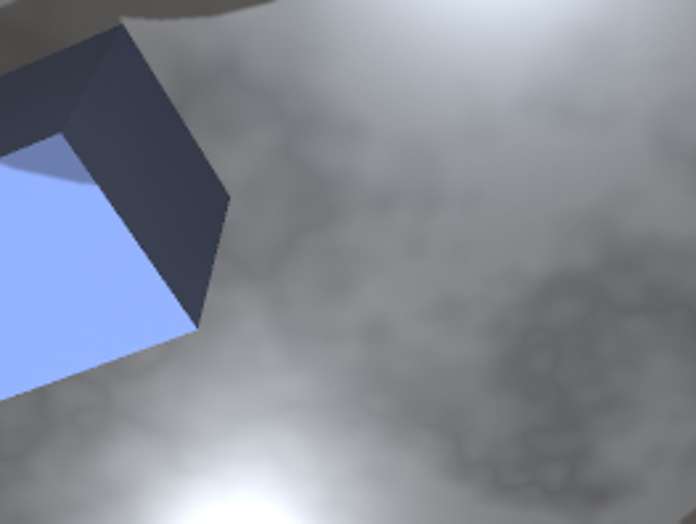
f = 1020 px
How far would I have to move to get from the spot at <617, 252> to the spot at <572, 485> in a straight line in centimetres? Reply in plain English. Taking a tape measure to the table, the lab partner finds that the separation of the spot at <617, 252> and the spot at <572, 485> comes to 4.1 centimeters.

The answer is 4.1 centimeters.

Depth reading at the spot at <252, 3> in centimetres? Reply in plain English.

Depth: 10.7 centimeters.

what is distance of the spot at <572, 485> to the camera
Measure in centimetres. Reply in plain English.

14.9 centimeters.

